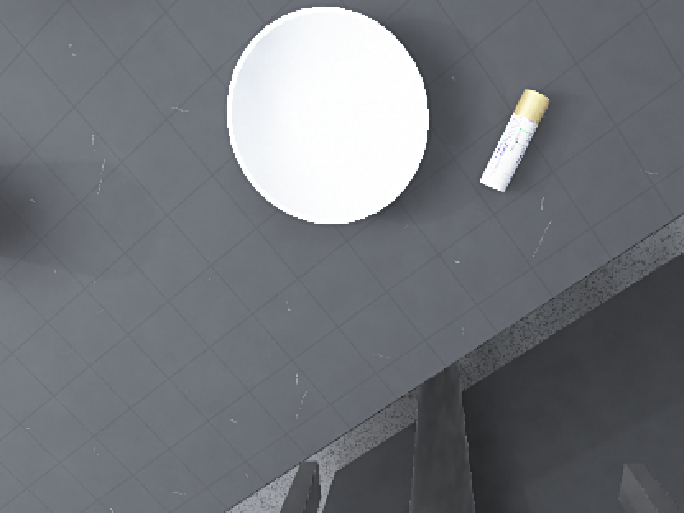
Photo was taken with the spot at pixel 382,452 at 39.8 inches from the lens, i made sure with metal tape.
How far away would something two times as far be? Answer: 79.6 inches
